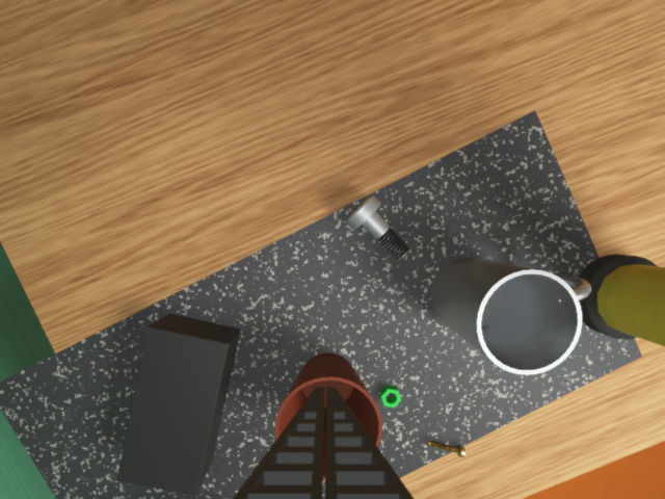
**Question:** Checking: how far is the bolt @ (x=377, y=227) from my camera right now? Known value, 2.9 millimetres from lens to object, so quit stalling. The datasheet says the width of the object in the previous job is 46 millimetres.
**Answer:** It looks closer to 298 millimetres, so I'd double-check that 2.9 millimetres.

